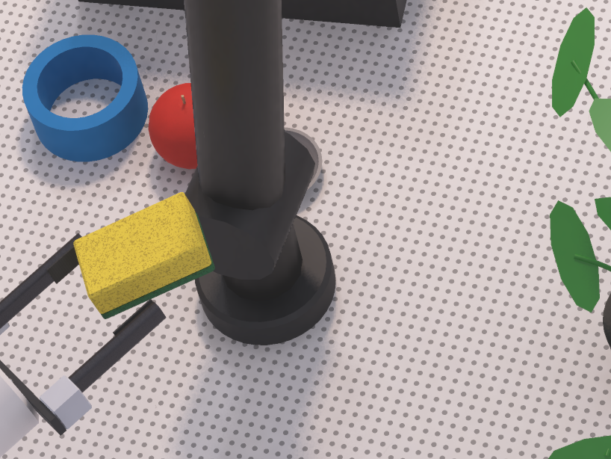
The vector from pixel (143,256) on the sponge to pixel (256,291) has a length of 0.25m.
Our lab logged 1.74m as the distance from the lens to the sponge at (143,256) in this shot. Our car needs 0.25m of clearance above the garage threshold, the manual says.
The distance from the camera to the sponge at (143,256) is 1.74m.
